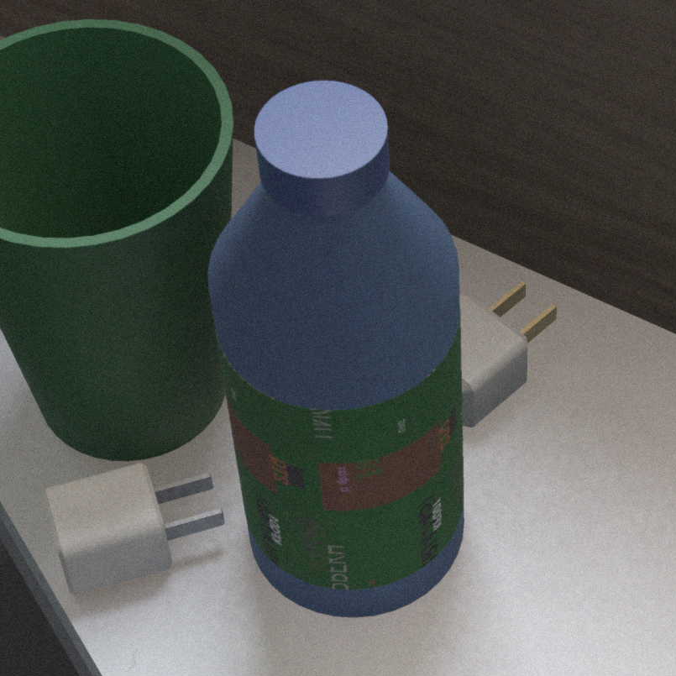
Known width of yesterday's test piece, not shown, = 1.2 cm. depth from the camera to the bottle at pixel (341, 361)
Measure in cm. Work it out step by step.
True size ≈ 6.0 cm
Edge pixels: (218, 353), (460, 345)
Size in pixels = √((460 − 218)² + (353 − 345)²) = 242 px
Focal length ≈ 2210 px
Depth = focal length × true size / size in pixels = 2210 × 6.0 / 242 = 54.8 cm
